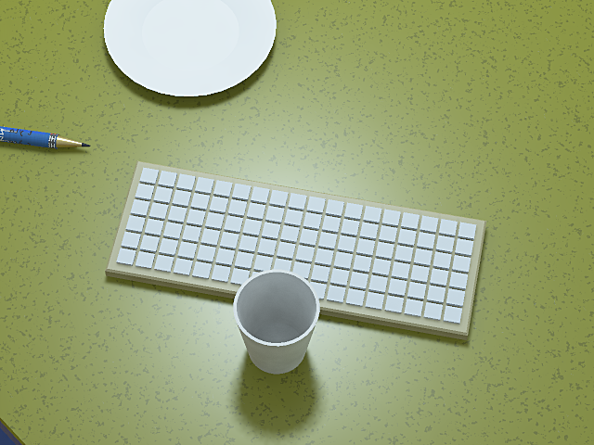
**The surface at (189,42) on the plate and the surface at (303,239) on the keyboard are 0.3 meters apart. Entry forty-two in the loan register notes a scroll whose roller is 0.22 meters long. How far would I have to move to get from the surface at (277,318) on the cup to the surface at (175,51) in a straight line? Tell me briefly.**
It comes to 0.4 meters.

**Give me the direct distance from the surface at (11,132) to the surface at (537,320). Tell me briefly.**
Straight line: 0.6 meters.

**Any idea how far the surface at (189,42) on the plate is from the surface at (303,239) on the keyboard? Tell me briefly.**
I'll go with the given 0.3 meters.

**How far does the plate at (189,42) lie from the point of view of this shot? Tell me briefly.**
It's 2 meters away.

